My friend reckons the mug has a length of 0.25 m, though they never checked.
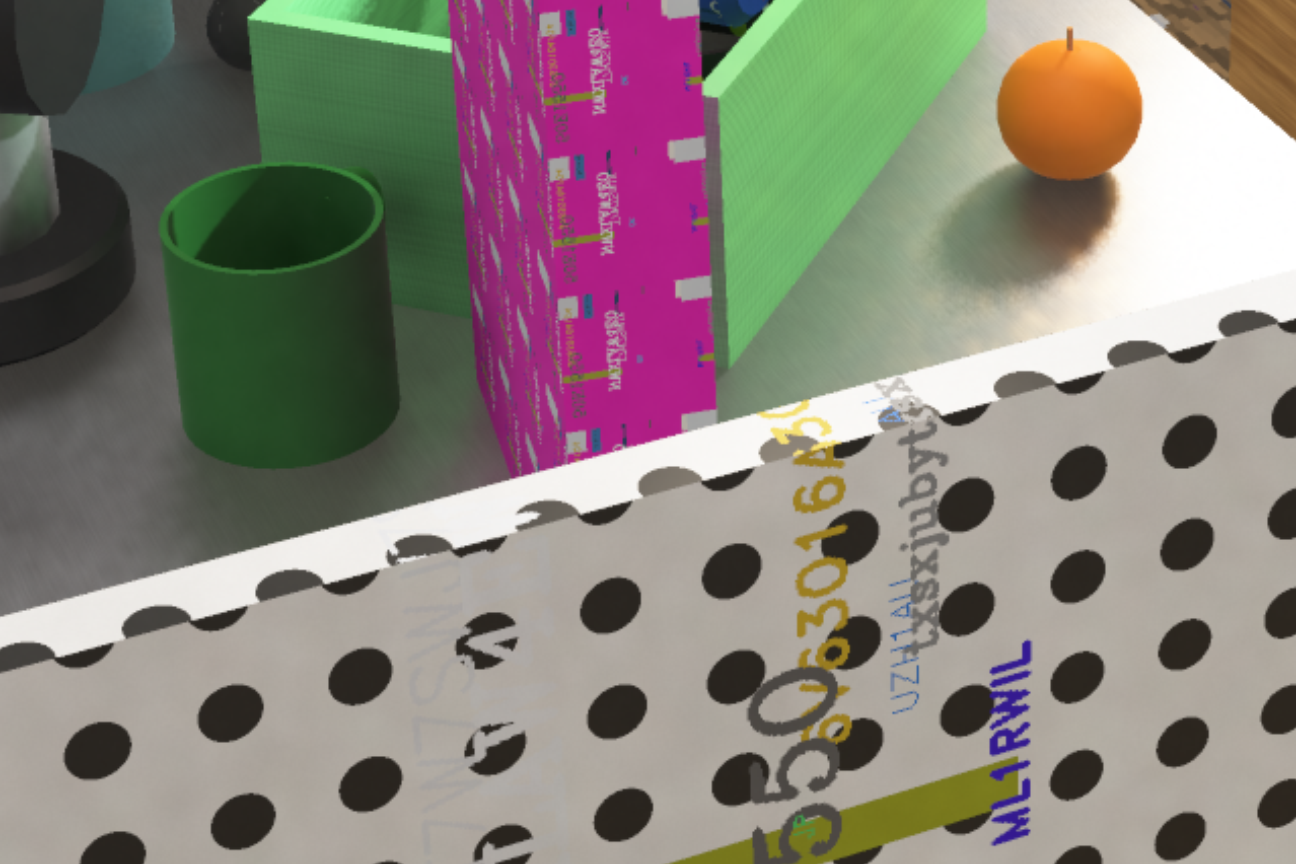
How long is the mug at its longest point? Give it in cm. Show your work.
Distance ≈ 154.0 cm
Opposite edges: (266, 163), (299, 465)
Size in pixels = √((299 − 266)² + (465 − 163)²) = 304 px
Focal length ≈ 4060 px
Physical size = distance × size in pixels / focal length = 154.0 × 304 / 4060 = 11.5 cm
